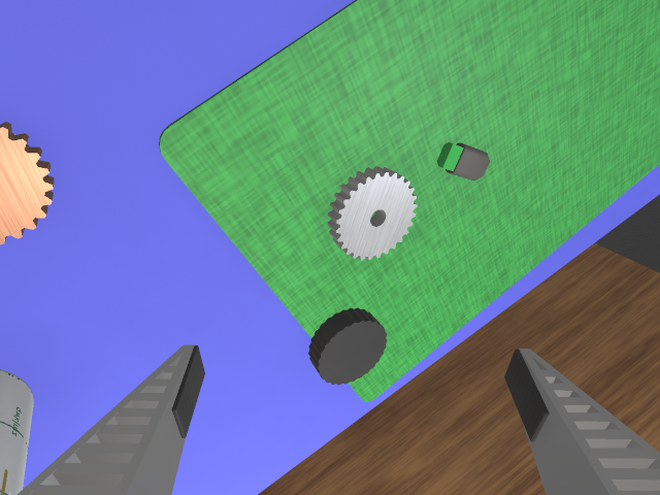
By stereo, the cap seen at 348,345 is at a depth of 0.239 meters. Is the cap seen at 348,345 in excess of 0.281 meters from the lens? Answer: no
